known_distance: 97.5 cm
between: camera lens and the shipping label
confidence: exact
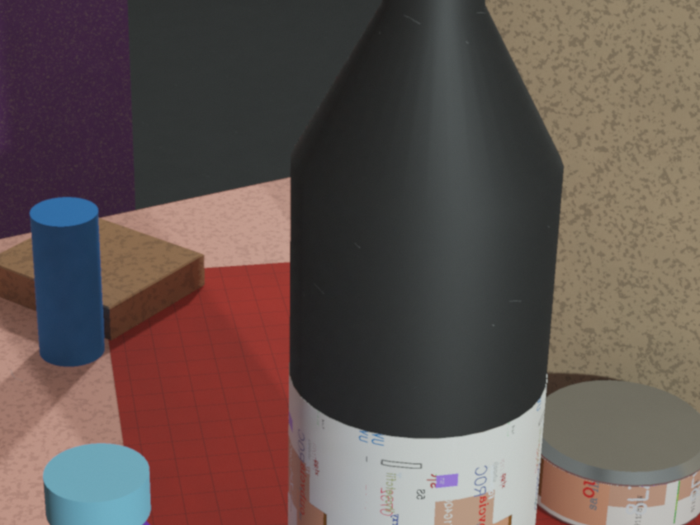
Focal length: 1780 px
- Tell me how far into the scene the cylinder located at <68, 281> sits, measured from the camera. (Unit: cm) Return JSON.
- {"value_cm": 88.6}
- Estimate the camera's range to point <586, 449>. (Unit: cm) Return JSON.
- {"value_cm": 78.6}
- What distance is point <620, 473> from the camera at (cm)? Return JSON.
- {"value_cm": 77.1}
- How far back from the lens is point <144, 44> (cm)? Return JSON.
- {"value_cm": 370.8}
